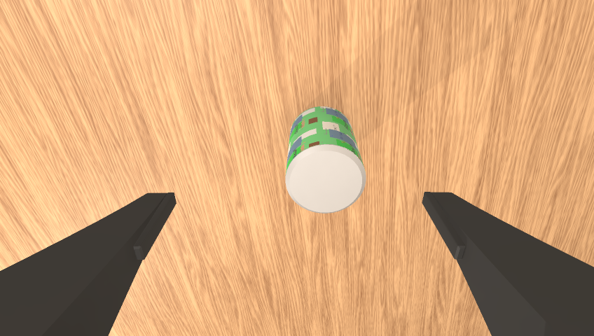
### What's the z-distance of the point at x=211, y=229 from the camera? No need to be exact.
48 centimeters.

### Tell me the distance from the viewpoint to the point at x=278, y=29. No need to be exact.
35 centimeters.

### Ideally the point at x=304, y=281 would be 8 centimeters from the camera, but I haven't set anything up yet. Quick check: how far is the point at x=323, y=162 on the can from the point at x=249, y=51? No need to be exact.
15 centimeters.

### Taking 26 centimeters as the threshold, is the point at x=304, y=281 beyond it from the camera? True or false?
True.

